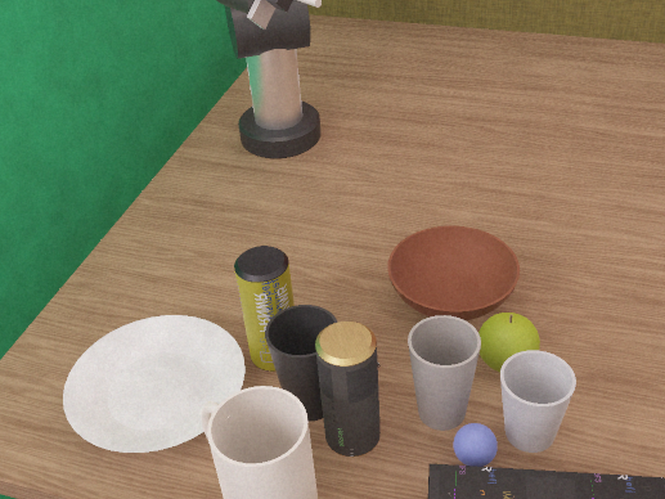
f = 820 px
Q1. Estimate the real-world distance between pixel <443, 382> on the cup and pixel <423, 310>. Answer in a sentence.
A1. The distance from pixel <443, 382> on the cup to pixel <423, 310> is 14.3cm.

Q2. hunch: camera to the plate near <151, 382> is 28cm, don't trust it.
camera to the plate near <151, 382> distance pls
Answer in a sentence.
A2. Along the camera's viewing axis, the plate near <151, 382> is 85.8cm out.

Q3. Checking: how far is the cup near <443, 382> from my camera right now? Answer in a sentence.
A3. Along the camera's viewing axis, the cup near <443, 382> is 73.5cm out.

